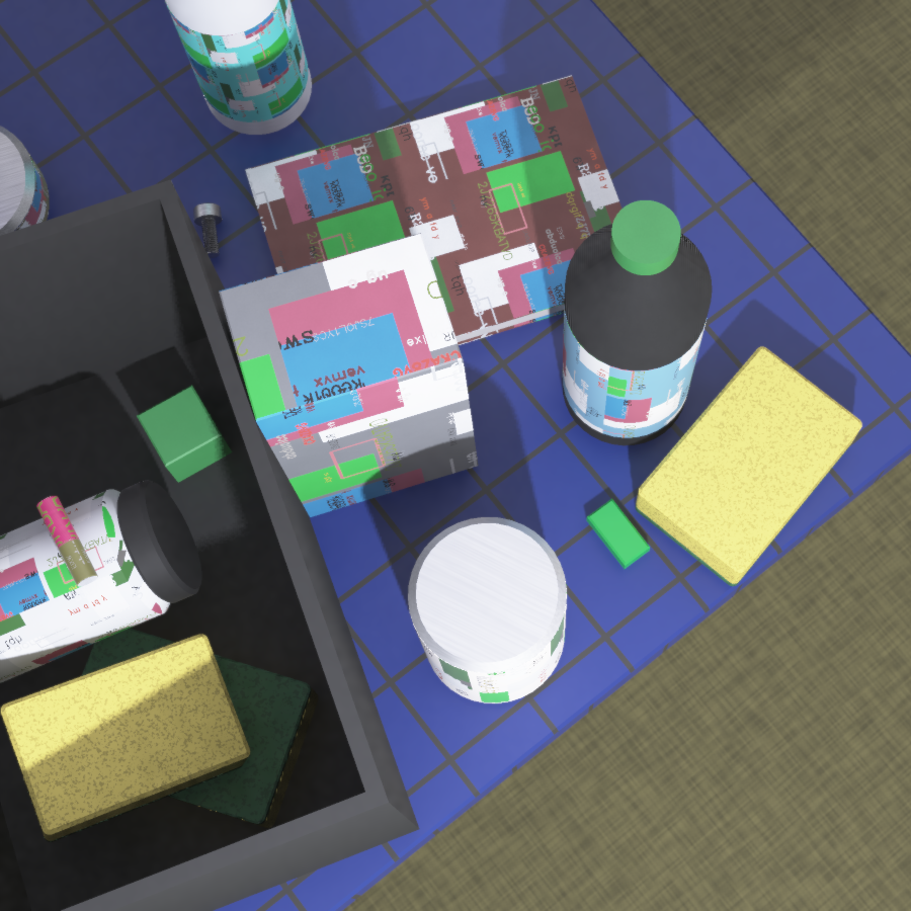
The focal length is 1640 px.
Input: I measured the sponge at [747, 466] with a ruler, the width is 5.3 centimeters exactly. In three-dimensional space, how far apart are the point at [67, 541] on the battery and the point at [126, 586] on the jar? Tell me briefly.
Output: I get 2.6 centimeters.
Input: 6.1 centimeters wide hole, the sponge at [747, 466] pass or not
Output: yes
